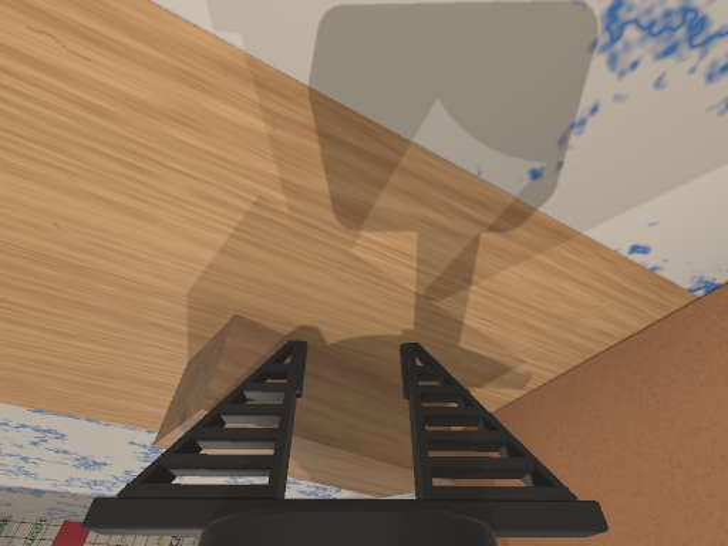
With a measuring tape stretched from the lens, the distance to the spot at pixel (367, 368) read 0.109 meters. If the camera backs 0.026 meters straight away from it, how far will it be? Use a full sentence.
It works out to 0.135 meters.
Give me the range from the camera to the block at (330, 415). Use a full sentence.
Seen from the camera, the block at (330, 415) lies at a depth of 0.093 meters.
